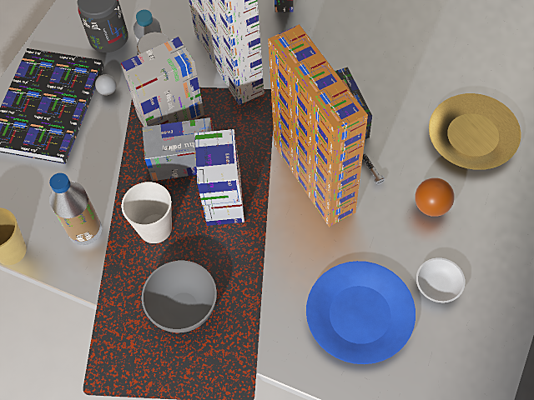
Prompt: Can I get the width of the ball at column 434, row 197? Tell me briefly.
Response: The ball at column 434, row 197: about 0.06 m.

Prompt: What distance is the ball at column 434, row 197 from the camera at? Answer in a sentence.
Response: It's 1.37 m away.

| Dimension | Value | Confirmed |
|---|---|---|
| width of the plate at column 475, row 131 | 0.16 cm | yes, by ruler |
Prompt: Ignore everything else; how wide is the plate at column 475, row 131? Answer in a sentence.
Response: About 0.16 m, going by the photo. Is 0.16 cm a typo?

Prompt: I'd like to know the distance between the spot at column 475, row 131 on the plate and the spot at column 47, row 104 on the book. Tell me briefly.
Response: Around 0.8 m, point to point.

